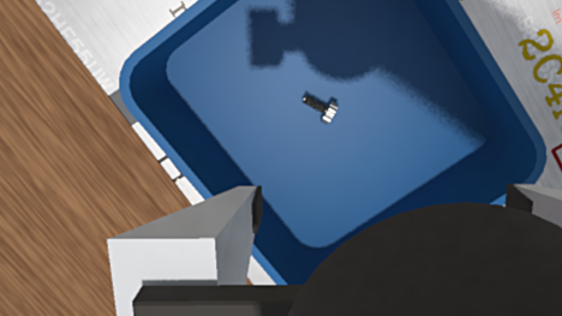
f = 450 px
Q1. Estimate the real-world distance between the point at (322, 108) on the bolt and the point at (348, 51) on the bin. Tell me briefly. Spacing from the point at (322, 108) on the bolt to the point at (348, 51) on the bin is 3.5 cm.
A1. Straight line: 3.5 cm.

